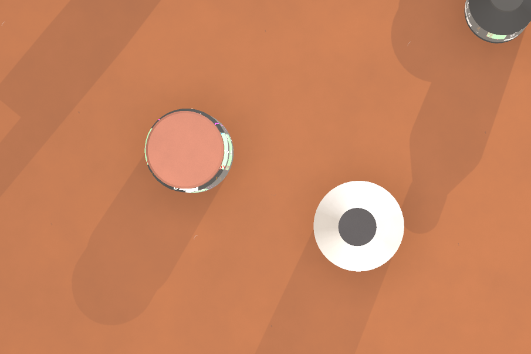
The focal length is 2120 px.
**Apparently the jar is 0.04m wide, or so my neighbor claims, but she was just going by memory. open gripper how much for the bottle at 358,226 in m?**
About 0.07m across.

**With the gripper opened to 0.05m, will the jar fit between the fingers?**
no

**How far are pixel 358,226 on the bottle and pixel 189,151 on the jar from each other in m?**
0.26m or so.

